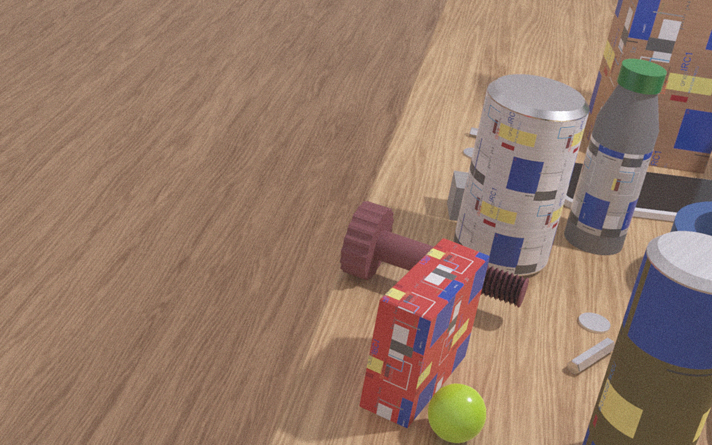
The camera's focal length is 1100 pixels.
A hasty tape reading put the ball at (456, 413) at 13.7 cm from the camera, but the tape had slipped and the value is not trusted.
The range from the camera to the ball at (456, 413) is 55.9 cm.
